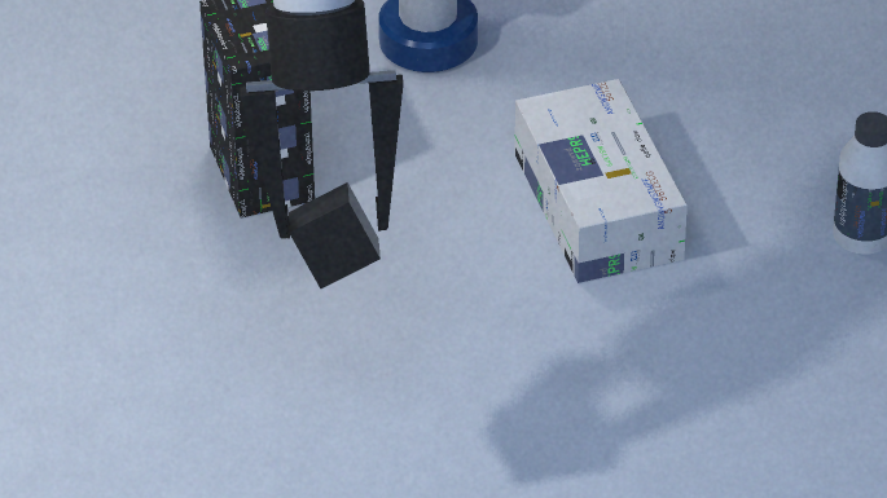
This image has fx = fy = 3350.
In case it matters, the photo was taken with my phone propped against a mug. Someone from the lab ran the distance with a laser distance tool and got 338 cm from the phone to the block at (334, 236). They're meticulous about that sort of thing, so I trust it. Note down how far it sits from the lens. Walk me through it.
Distance ≈ 338.0 cm (your figure)
Answer: 338.0 cm
